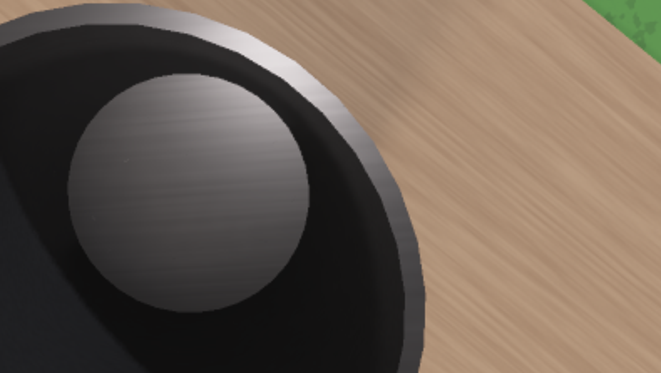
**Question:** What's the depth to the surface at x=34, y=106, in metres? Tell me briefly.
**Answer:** Somewhere near 0.191m.

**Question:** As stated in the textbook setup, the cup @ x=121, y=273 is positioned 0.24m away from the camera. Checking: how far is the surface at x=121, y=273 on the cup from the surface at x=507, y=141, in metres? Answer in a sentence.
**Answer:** It comes to 0.097m.

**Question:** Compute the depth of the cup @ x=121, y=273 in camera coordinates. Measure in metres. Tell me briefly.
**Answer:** Using the given value, 0.24m.

